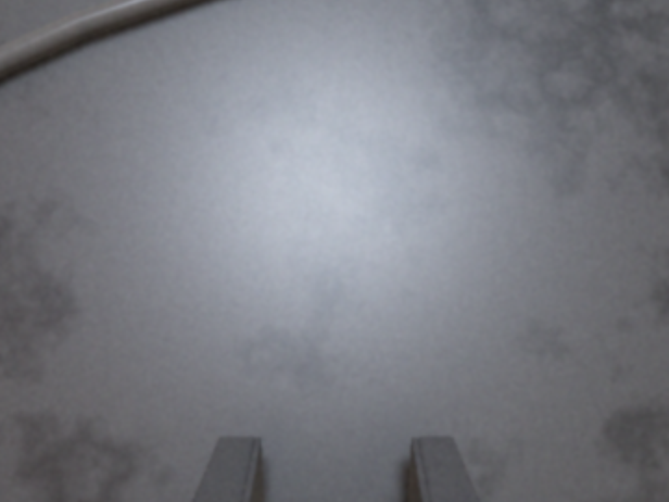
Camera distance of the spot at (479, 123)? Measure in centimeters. roughly 15.3 cm
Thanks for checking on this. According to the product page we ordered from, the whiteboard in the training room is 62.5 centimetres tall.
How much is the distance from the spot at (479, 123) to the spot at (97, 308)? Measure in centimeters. roughly 10.3 cm
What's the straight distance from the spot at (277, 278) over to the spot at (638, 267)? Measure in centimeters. roughly 8.7 cm
